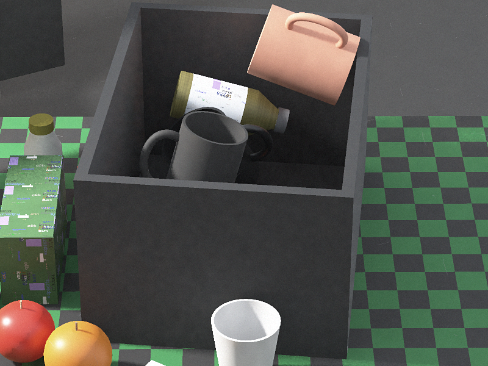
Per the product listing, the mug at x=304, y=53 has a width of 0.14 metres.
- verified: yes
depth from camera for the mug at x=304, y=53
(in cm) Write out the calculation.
Real size = 14.0 cm (from the question)
Edge pixels: (260, 35), (350, 69)
Size in the image = √((350 - 260)² + (69 - 35)²) = 96 px
Focal length ≈ 1860 px
Distance = focal length · real size / size in the image = 1860 · 14.0 / 96 = 271.2 cm
